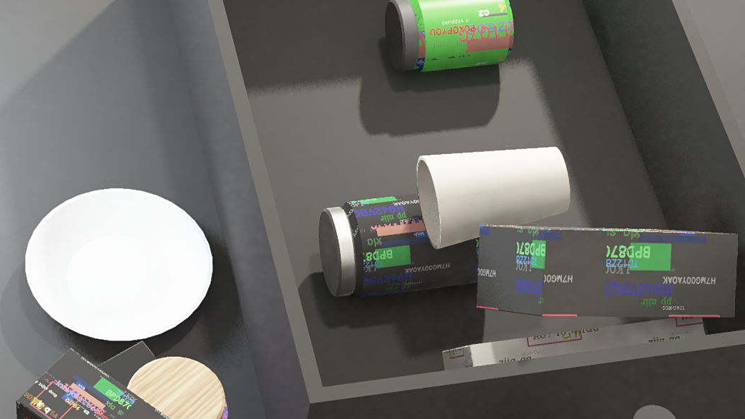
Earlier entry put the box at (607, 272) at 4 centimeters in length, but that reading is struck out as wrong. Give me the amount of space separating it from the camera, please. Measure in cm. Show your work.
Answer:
True span ≈ 20.1 cm
Endpoints: (478, 269), (735, 276)
Span in the image = √((735 - 478)² + (276 - 269)²) = 257 px
Focal length ≈ 2170 px
Distance = focal length × true span / span in the image = 2170 × 20.1 / 257 = 169.7 cm
